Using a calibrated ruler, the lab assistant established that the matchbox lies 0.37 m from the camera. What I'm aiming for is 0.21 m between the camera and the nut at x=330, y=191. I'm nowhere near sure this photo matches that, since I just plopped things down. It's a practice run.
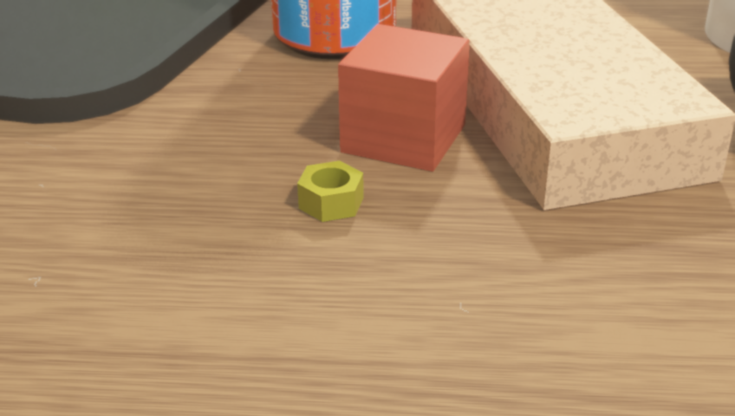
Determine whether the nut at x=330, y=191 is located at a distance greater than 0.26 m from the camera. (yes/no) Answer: yes
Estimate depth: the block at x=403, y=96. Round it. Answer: roughly 0.35 m
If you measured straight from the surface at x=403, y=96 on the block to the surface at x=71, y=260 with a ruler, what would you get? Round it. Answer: roughly 0.12 m
